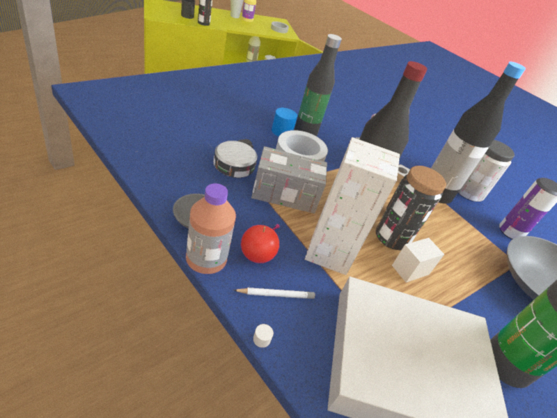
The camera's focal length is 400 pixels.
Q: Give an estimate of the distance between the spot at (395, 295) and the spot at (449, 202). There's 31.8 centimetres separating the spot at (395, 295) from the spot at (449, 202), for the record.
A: 31.8 centimetres
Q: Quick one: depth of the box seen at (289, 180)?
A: 59.9 centimetres
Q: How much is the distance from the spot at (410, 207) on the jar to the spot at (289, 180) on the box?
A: 17.7 centimetres
